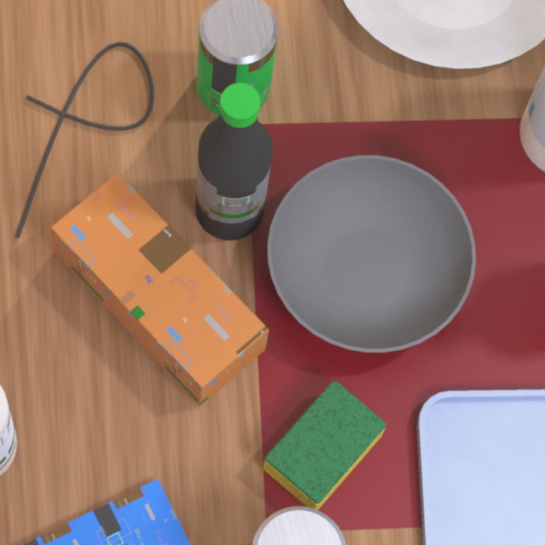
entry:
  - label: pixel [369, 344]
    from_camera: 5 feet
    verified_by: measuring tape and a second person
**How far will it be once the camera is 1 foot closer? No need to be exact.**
4 feet

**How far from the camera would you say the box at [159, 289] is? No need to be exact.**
~5 feet

